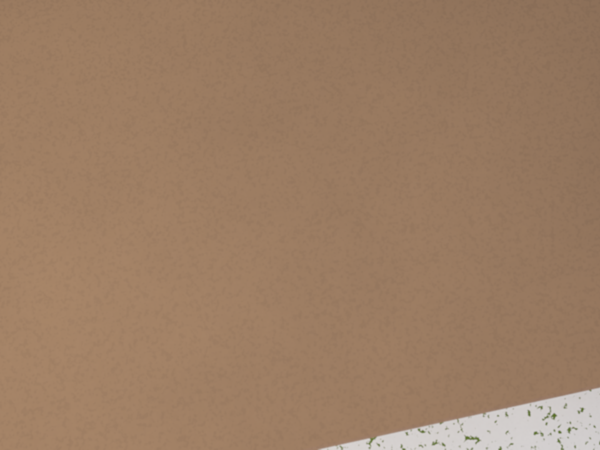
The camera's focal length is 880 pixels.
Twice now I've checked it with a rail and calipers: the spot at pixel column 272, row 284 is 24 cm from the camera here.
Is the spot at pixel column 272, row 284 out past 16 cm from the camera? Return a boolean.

true

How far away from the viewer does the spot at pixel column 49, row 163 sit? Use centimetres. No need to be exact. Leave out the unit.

25

